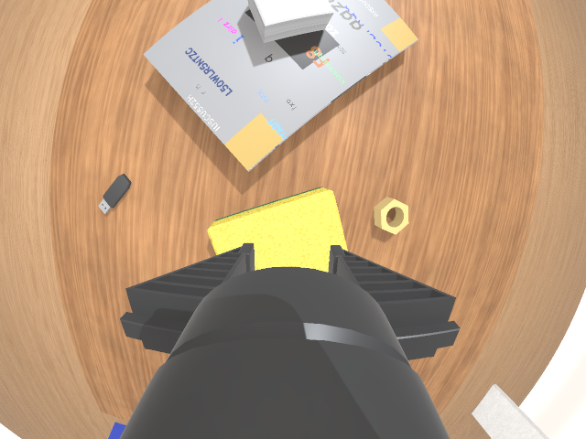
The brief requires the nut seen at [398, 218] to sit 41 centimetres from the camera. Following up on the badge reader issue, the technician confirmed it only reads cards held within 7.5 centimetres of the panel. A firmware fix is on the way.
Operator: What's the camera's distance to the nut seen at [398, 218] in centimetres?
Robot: The camera is 25.2 cm from the nut seen at [398, 218].
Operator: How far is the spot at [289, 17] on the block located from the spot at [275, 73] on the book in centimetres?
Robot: approx 5 cm
